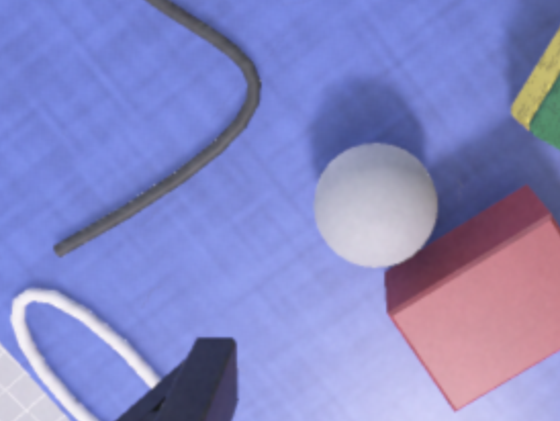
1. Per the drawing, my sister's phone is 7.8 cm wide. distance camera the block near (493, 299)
24.2 cm
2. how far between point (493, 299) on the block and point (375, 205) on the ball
4.7 cm
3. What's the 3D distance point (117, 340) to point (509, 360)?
13.8 cm
